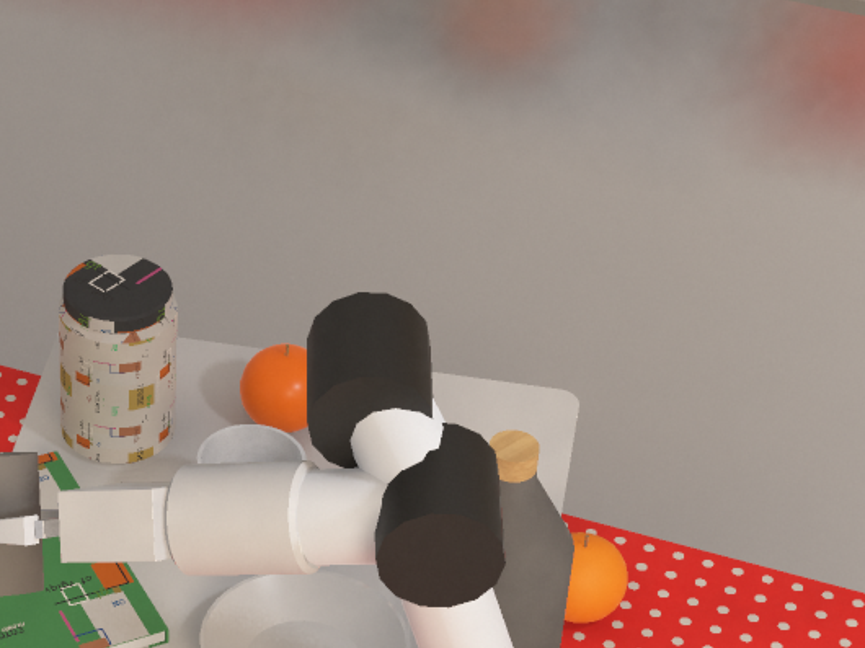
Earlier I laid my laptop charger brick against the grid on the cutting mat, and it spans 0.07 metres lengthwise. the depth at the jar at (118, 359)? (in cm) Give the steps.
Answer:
Real size ≈ 15.7 cm
Opposite edges: (118, 255), (118, 462)
Size in pixels = 462 - 255 = 207 px
Focal length ≈ 2850 px
Distance from the camera = focal length × real size / size in pixels = 2850 × 15.7 / 207 = 216.2 cm
